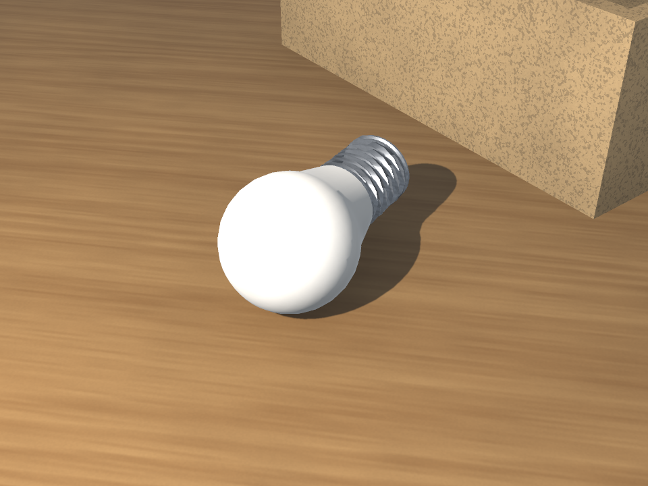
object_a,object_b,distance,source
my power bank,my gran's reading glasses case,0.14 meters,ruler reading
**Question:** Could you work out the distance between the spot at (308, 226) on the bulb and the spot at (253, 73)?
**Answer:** ~0.19 meters

